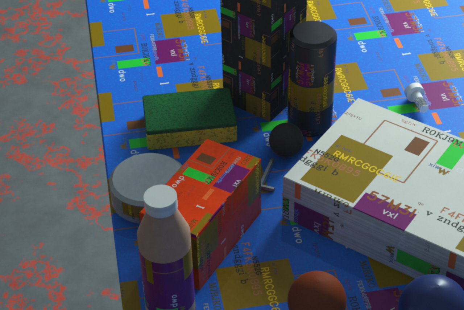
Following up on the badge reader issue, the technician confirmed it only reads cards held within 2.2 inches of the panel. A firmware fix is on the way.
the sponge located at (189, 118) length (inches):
4.1
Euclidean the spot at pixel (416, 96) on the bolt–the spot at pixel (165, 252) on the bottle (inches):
17.6
